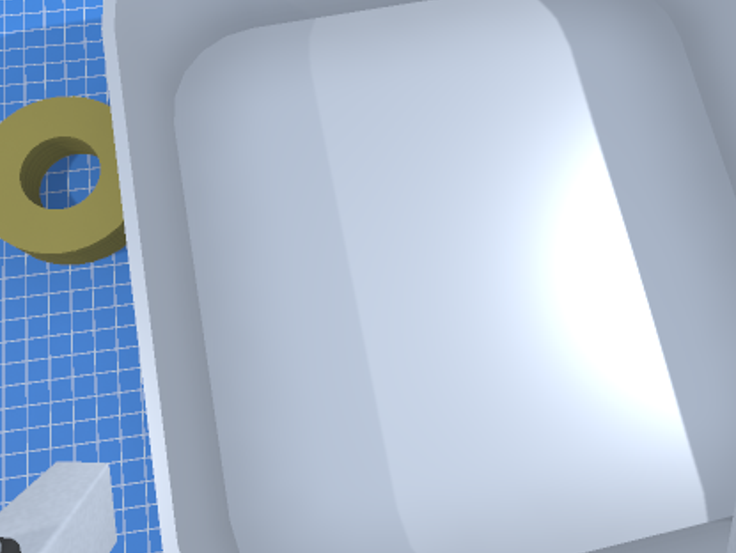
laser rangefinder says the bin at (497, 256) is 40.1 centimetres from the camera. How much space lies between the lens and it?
40.1 centimetres.
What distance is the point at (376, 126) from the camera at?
41.9 centimetres.
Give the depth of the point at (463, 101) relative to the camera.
42.2 centimetres.
